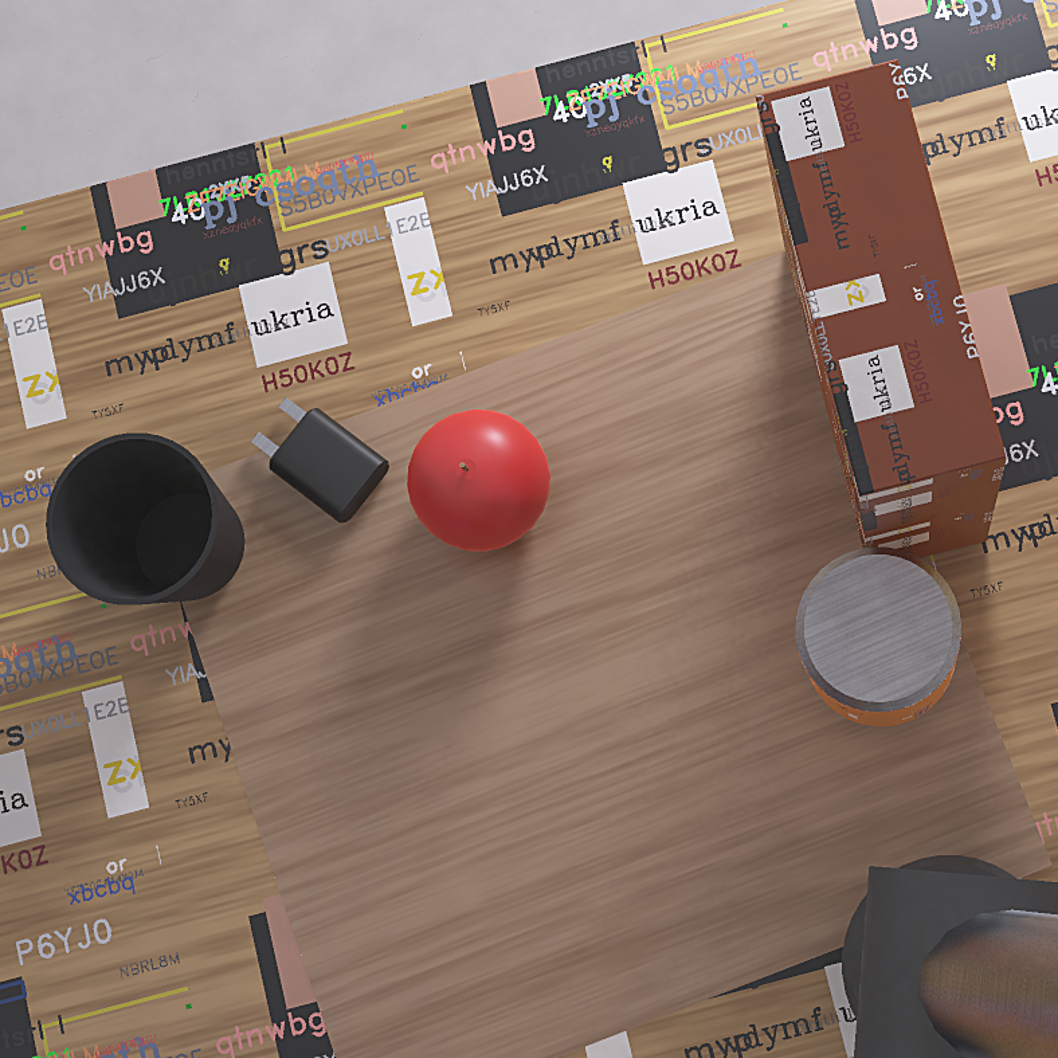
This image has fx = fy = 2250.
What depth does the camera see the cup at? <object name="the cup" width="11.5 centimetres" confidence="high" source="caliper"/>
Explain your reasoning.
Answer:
Real size = 11.5 cm (as stated)
Opposite edges: (46, 525), (234, 510)
Apparent size = sqrt((234 - 46)^2 + (525 - 510)^2) = 189 px
Distance = focal length * real size / apparent size = 2250 * 11.5 / 189 = 136.9 cm
